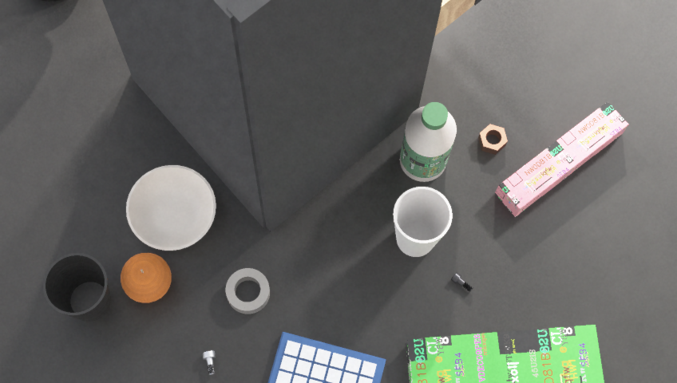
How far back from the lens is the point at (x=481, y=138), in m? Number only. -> 1.46
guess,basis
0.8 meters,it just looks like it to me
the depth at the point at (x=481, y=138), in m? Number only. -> 1.46
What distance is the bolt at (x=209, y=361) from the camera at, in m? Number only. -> 1.38
